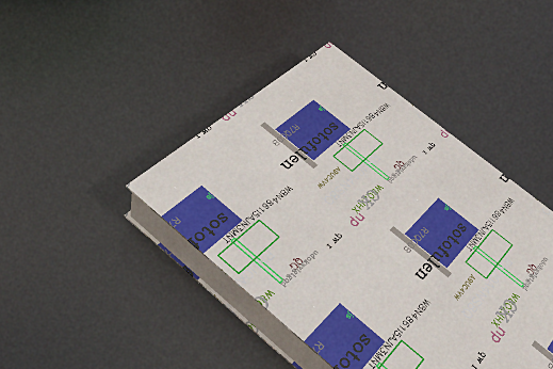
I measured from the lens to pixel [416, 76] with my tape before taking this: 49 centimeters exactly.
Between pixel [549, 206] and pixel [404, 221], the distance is 12 centimeters.
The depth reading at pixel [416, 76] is 49 centimeters.
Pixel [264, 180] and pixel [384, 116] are 9 centimeters apart.
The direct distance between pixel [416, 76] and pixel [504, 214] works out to 13 centimeters.
